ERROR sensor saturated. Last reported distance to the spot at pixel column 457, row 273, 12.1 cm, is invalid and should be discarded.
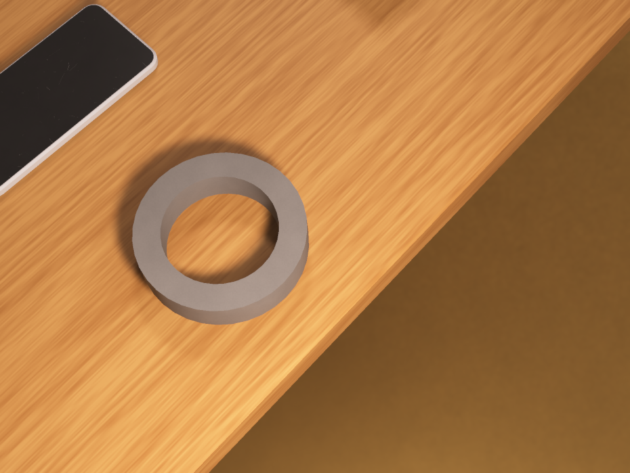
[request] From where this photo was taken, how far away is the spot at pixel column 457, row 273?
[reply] 164.1 cm
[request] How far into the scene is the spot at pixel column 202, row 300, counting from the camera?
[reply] 65.4 cm
